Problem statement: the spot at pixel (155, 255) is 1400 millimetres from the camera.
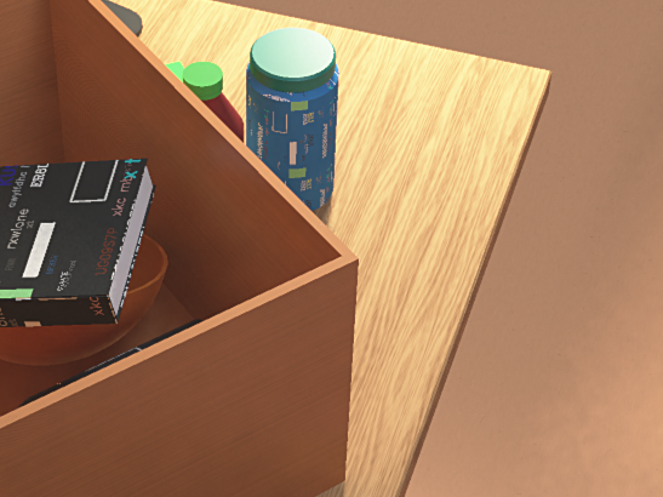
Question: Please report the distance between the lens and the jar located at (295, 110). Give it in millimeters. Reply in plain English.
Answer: The camera is 1442 millimetres from the jar located at (295, 110).

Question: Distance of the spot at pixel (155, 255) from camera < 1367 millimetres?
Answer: No.

